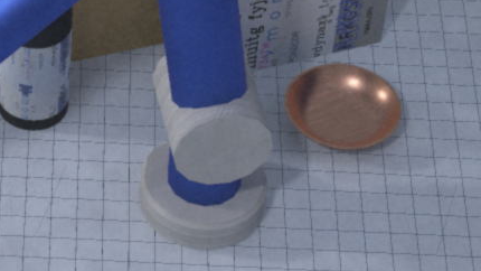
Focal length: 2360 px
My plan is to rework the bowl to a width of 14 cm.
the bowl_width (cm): 11
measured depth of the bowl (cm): 227
